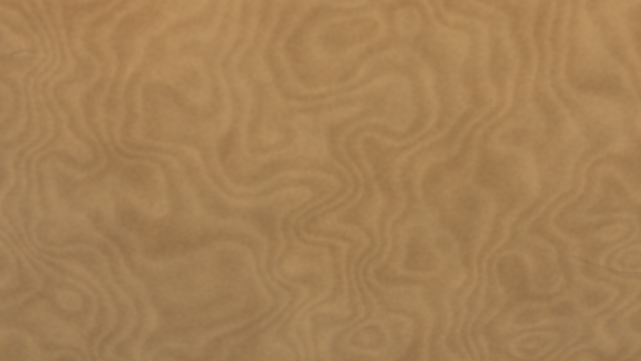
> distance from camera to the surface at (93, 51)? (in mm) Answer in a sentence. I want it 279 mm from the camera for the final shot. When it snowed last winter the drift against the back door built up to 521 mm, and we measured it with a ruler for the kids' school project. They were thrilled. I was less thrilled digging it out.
I'd estimate 323 mm.
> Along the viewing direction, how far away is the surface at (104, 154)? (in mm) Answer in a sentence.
I'd estimate 337 mm.
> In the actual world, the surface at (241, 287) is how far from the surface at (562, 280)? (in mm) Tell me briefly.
Straight line: 62 mm.
